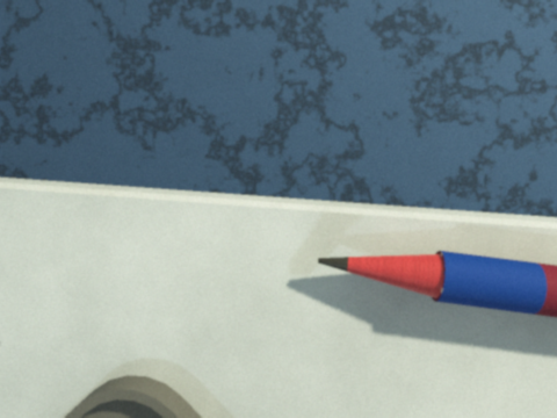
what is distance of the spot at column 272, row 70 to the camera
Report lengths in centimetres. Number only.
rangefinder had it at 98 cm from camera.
98
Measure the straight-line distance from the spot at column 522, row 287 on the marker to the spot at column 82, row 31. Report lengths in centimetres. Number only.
112.1
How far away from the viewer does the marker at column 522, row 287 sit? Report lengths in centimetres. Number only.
13.5
